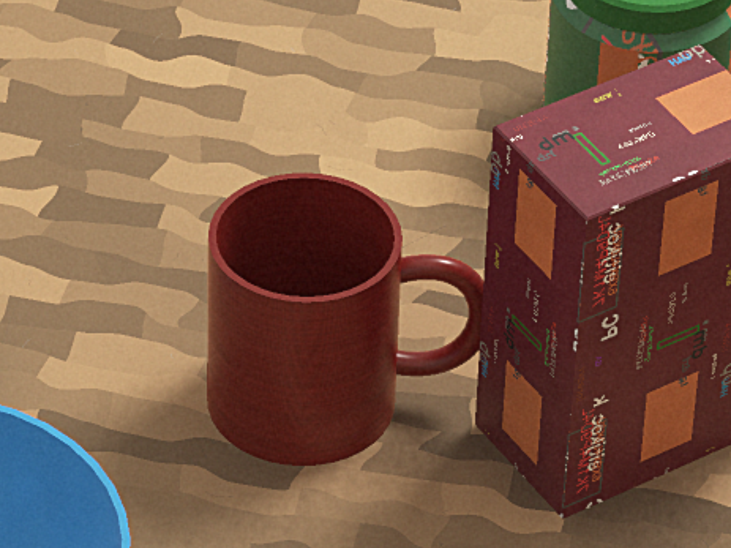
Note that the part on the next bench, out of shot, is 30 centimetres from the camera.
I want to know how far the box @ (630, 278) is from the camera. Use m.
1.69 meters
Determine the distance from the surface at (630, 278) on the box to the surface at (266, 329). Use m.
0.14 meters
